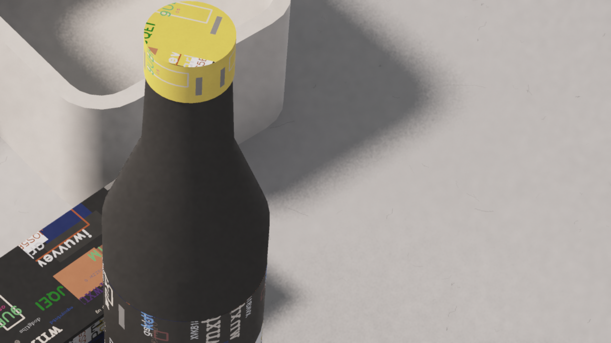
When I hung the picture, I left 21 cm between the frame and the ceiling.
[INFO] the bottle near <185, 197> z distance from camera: 72.3 cm
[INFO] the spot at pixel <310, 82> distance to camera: 99.4 cm
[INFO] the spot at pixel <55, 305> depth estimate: 85.2 cm
